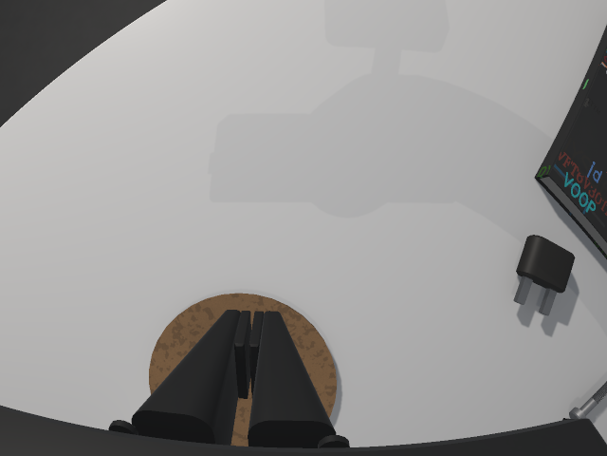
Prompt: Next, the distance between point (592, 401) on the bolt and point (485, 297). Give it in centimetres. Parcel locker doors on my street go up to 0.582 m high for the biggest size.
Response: 12.6 cm

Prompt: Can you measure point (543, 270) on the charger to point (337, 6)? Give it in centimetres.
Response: 20.1 cm

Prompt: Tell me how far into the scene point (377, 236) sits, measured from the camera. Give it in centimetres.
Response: 21.7 cm

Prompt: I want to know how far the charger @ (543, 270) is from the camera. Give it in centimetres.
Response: 20.7 cm

